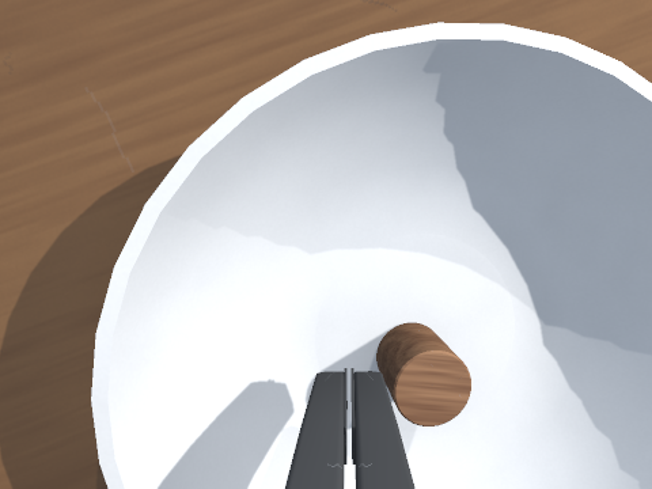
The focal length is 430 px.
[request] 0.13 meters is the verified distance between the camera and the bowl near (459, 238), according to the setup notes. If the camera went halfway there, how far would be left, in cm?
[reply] 6.5
